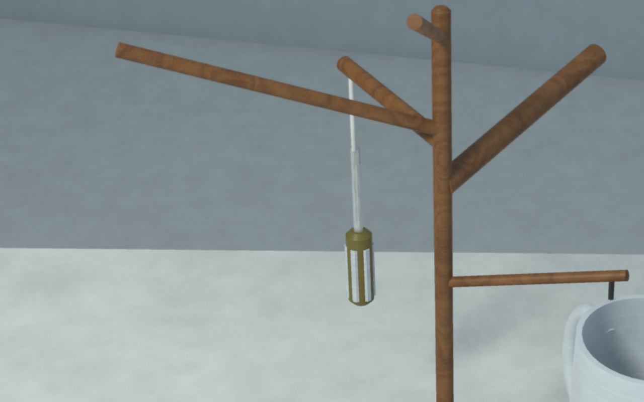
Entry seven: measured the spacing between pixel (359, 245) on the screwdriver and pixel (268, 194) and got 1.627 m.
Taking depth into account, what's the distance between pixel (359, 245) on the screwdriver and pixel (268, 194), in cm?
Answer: 162.7
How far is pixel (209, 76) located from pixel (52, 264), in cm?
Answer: 37.3
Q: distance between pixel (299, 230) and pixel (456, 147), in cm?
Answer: 36.7
